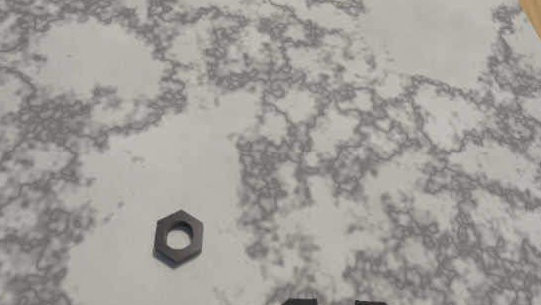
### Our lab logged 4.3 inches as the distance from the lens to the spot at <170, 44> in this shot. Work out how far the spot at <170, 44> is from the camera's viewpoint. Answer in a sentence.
The distance from the camera to the spot at <170, 44> is 4.3 inches.

